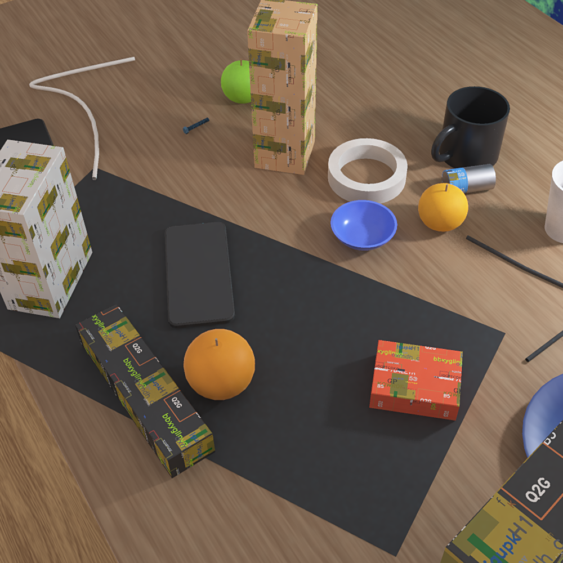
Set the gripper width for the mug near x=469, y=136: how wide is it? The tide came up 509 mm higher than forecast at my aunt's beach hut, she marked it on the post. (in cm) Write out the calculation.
Distance from the camera ≈ 109.1 cm
Edge pixels: (443, 121), (503, 135)
Size in the image = √((503 − 443)² + (135 − 121)²) = 62 px
Focal length ≈ 840 px
Real size = distance from the camera × size in the image / focal length = 109.1 × 62 / 840 = 8.1 cm
